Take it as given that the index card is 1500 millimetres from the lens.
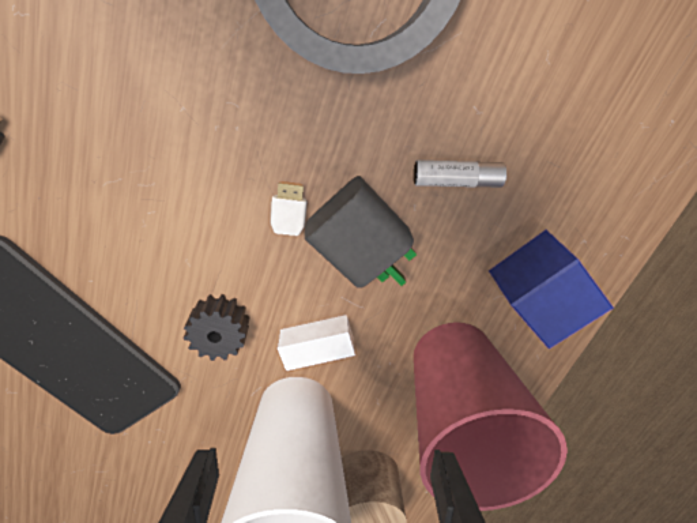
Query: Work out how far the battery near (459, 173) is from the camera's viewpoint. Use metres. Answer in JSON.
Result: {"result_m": 0.254}
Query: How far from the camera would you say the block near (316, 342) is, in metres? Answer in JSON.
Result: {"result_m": 0.295}
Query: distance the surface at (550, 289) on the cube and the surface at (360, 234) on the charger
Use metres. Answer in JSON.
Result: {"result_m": 0.111}
